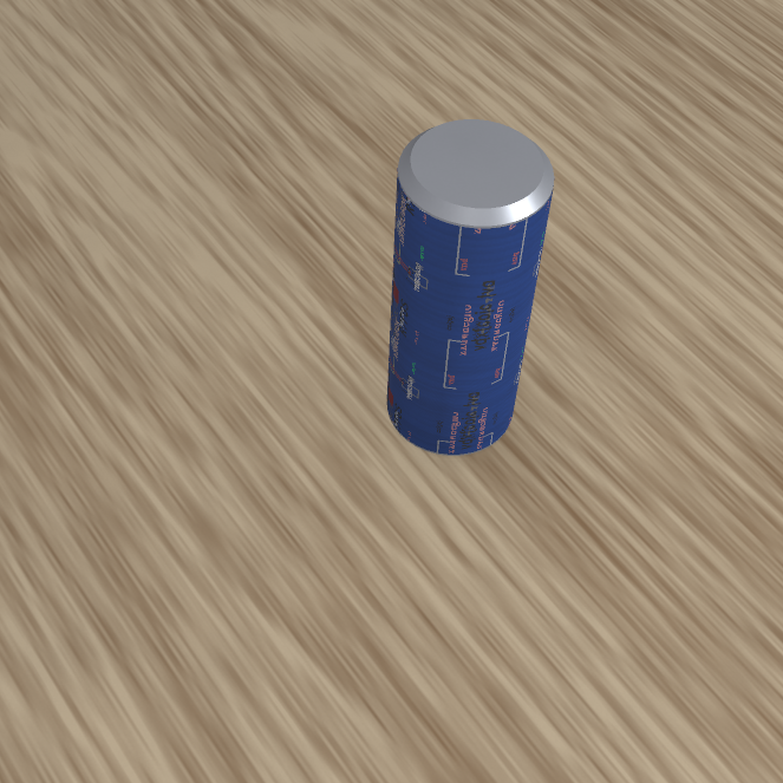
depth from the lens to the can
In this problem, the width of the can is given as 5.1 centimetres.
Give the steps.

Real size = 5.1 cm (from the question)
Edges: (392, 284), (534, 290)
Size in the image = sqrt((534 - 392)^2 + (290 - 284)^2) = 142 px
Focal length ≈ 1240 px
Distance from the camera = focal length * real size / size in the image = 1240 * 5.1 / 142 = 44.5 cm
